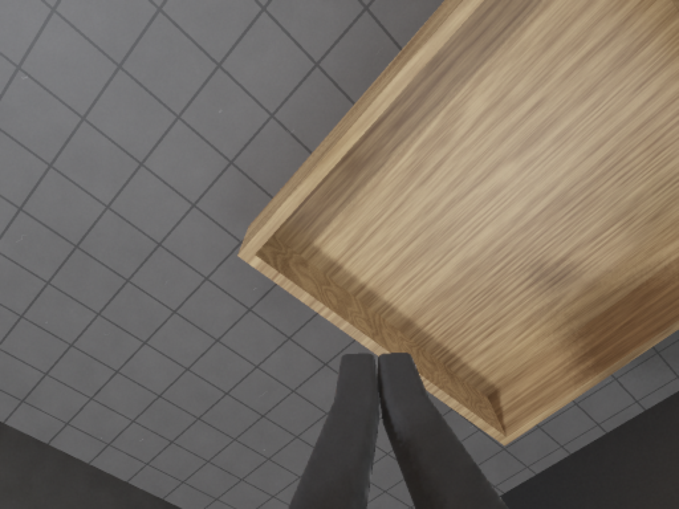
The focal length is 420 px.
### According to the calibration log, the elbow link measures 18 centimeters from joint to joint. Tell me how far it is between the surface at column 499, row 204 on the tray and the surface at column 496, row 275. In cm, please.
4.7 centimeters.

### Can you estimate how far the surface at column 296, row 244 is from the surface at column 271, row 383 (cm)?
11.4 centimeters.

